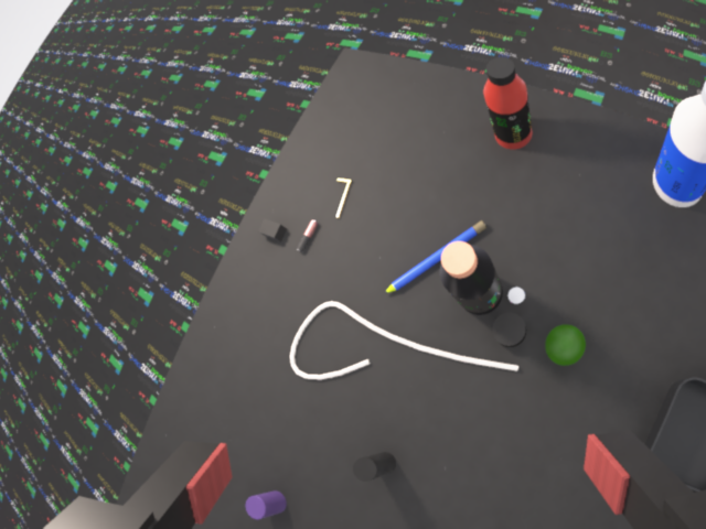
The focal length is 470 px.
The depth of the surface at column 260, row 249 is 65.9 centimetres.
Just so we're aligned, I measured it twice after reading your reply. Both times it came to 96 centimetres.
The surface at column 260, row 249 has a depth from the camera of 96 centimetres.
